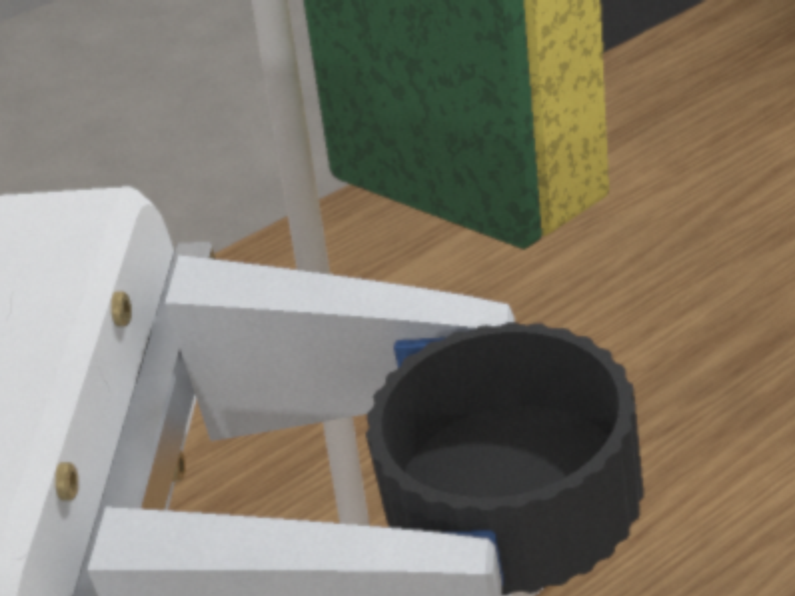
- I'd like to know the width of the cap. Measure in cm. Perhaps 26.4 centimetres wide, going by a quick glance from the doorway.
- 3.5 centimetres
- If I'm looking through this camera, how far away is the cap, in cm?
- 25.9 centimetres
